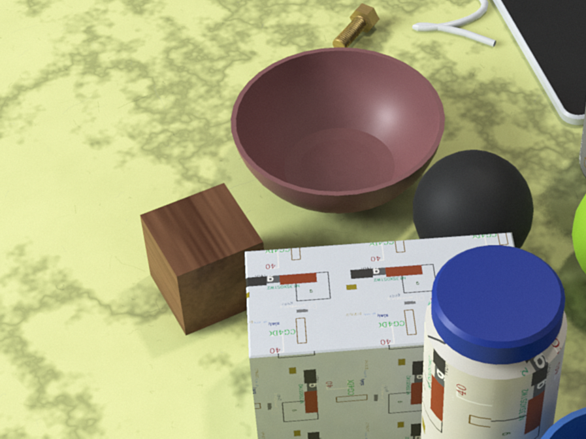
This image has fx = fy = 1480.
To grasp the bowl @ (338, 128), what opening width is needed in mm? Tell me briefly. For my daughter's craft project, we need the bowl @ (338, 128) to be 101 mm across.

Width-wise, the bowl @ (338, 128) comes in at 121 mm.

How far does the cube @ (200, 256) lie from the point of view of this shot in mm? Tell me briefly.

Relative to the camera, the cube @ (200, 256) sits at a depth of 770 mm.

